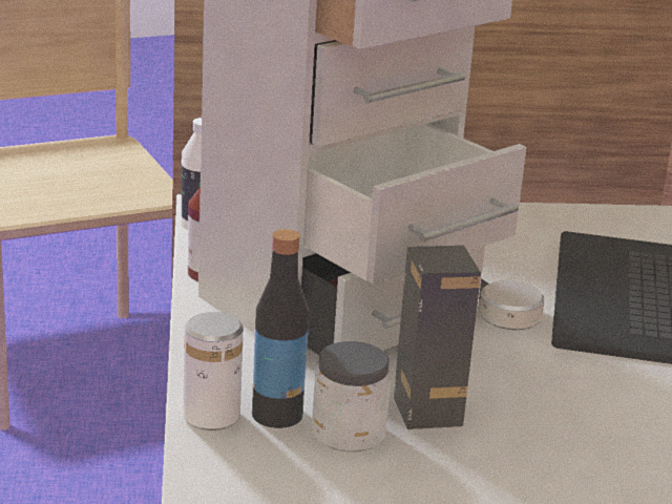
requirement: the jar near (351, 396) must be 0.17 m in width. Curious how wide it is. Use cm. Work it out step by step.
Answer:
Depth ~ 157.0 cm
Edge pixels: (314, 394), (389, 398)
Apparent size = sqrt((389 - 314)**2 + (398 - 394)**2) = 75 px
Focal length ~ 1410 px
Actual size = depth * apparent size / focal length = 157.0 * 75 / 1410 = 8.4 cm
